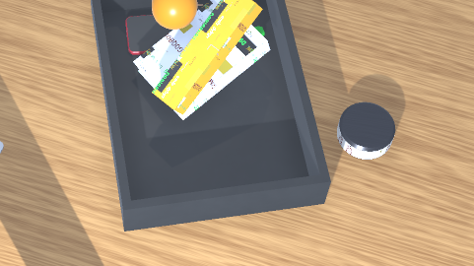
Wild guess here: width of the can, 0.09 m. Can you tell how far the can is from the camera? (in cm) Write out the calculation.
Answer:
True size: about 8.6 cm
Edges: (337, 131), (394, 131)
Size in pixels = 394 - 337 = 57 px
Focal length: about 1150 px
Depth = focal length * true size / size in pixels = 1150 * 8.6 / 57 = 173.5 cm
